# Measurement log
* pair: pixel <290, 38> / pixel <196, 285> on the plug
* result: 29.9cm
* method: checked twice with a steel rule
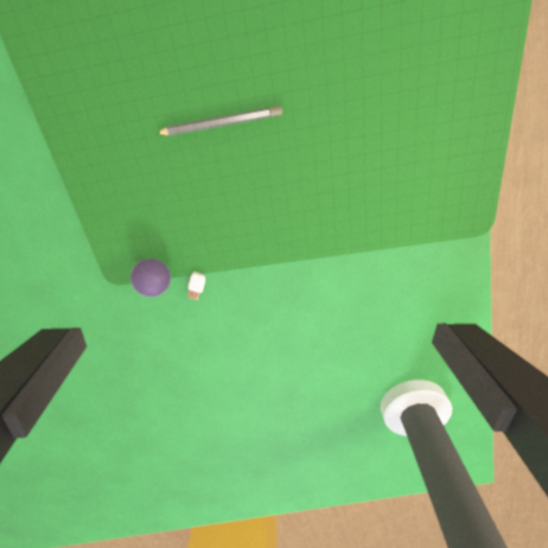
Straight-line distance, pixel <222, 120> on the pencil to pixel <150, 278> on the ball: 20.1cm.
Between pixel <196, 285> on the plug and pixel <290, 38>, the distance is 29.9cm.
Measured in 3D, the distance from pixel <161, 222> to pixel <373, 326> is 33.2cm.
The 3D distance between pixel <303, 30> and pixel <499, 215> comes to 155cm.
